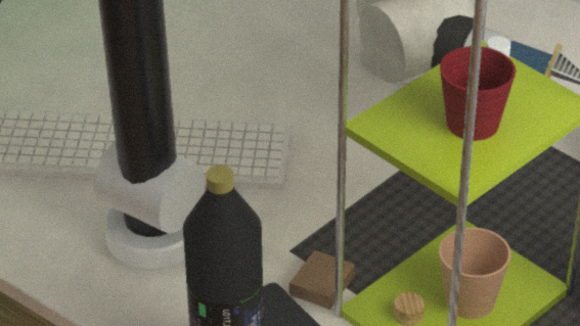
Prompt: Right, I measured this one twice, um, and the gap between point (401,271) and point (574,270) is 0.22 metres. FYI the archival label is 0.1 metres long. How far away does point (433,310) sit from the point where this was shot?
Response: 1.97 metres

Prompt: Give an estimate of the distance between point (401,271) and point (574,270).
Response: 0.22 metres

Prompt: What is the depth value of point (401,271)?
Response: 2.02 metres

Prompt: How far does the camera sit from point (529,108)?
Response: 1.8 metres

